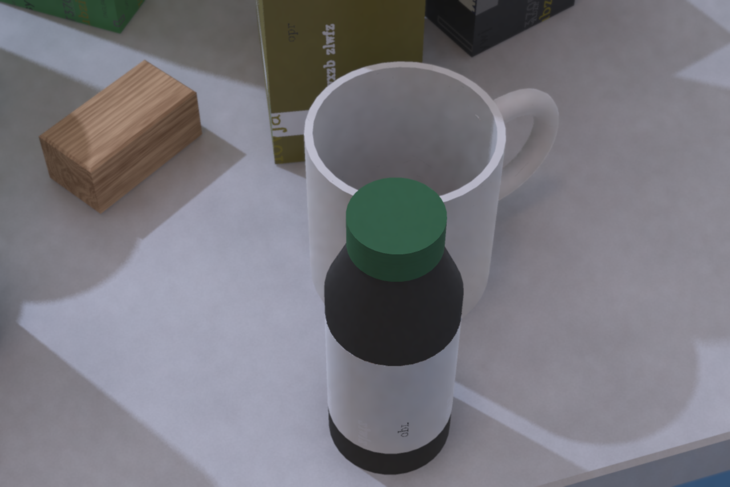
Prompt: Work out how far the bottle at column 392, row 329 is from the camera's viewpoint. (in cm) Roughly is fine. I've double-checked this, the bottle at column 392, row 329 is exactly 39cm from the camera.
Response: 39cm from the camera.

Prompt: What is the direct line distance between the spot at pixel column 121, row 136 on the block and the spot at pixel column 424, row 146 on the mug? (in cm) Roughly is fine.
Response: It comes to 12cm.

